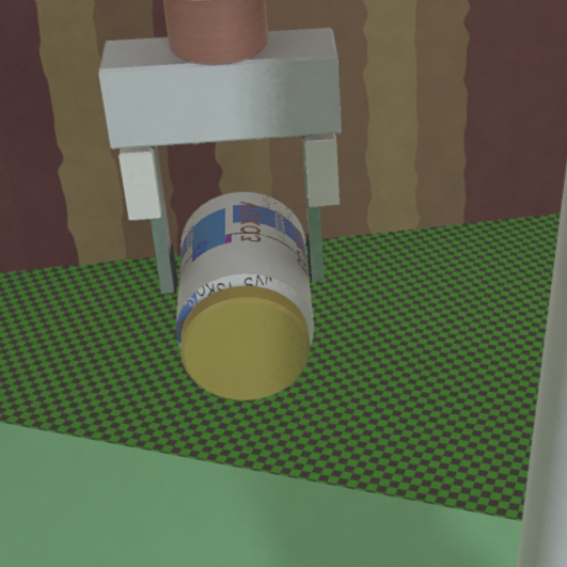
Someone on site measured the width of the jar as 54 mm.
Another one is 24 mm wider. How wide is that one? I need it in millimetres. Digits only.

78

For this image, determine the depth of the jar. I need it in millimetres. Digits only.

478

